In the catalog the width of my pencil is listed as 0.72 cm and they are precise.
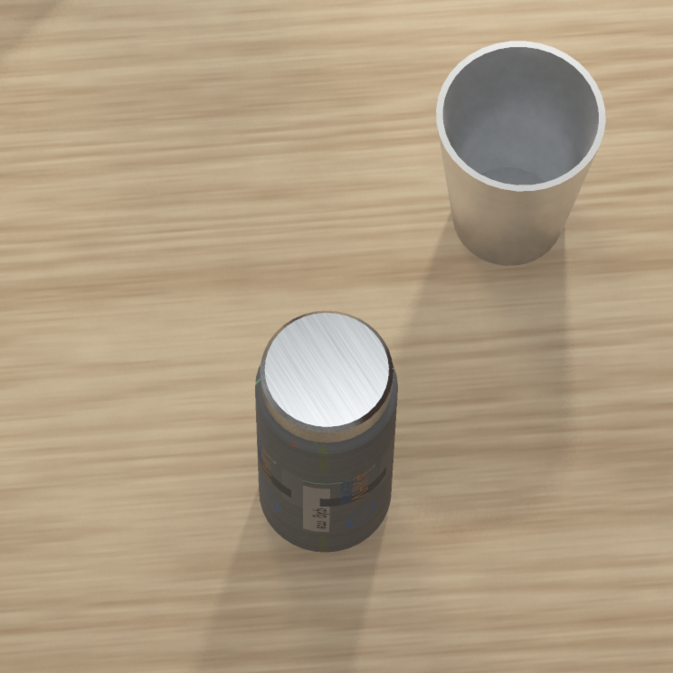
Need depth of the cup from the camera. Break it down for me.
Actual size ≈ 7.3 cm
Edges: (436, 117), (582, 182)
Size in pixels = √((582 − 436)² + (182 − 117)²) = 160 px
Focal length ≈ 3290 px
Distance = focal length × actual size / size in pixels = 3290 × 7.3 / 160 = 150.1 cm
